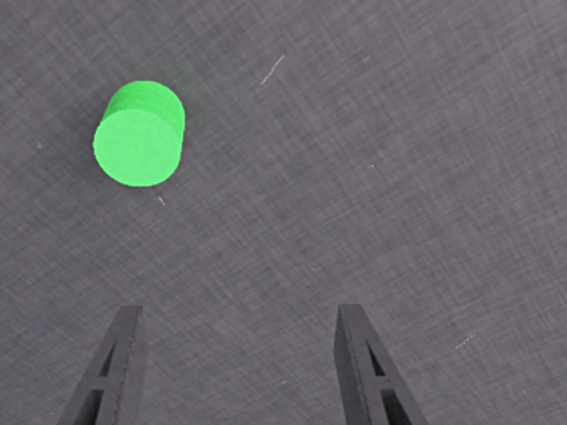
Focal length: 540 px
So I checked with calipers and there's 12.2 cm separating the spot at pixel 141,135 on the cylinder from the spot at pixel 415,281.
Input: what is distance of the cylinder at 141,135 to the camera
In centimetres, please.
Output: 14.5cm
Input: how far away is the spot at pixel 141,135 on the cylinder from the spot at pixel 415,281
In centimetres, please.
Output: 12.2cm
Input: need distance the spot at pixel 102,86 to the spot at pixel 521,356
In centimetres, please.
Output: 20.3cm
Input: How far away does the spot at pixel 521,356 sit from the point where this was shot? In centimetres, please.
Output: 24.3cm
